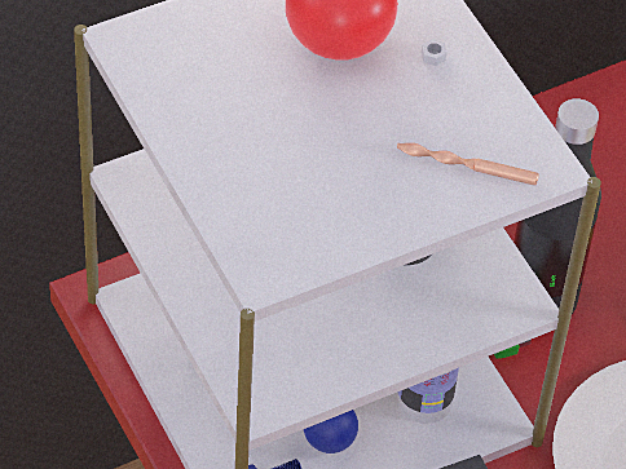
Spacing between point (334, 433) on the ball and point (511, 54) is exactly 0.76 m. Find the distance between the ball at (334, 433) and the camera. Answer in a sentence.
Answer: Relative to the camera, the ball at (334, 433) sits at a depth of 1.84 m.
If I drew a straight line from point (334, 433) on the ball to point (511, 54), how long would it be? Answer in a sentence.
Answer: The direct distance between point (334, 433) on the ball and point (511, 54) works out to 0.76 m.
